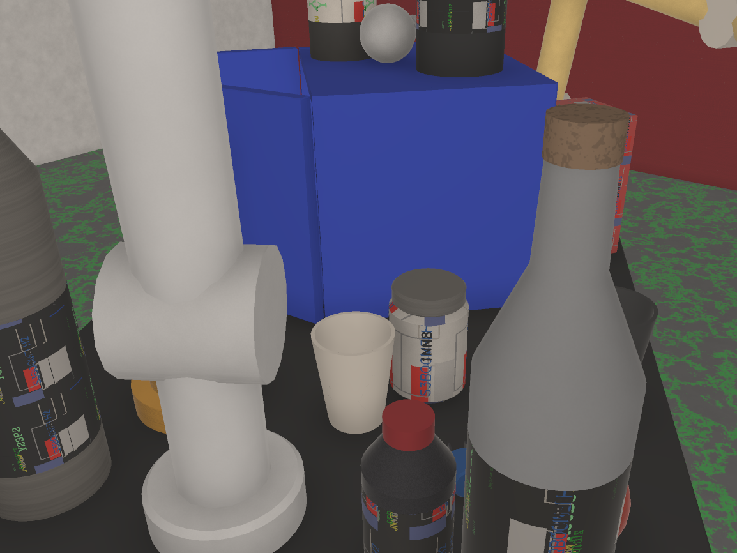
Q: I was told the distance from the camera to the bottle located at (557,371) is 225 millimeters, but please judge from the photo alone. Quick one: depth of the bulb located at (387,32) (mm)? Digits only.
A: 709
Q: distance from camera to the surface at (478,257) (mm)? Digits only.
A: 704
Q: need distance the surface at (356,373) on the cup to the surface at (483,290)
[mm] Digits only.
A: 244
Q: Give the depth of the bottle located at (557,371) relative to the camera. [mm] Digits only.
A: 277
